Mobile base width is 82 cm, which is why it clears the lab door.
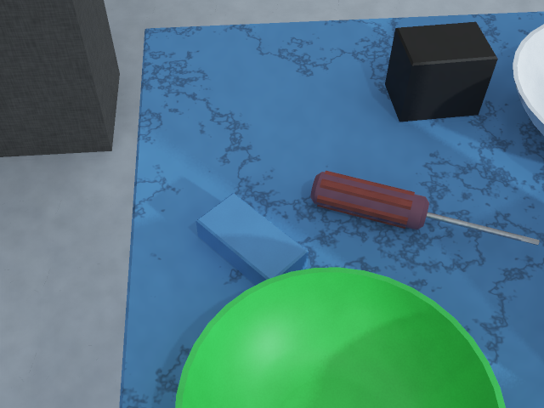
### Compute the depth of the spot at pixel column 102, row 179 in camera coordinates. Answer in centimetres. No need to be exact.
The distance between the lens and the spot at pixel column 102, row 179 is 168 cm.

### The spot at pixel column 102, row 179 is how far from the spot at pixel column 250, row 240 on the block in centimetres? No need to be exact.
The straight-line distance between the spot at pixel column 250, row 240 on the block and the spot at pixel column 102, row 179 is 139 cm.

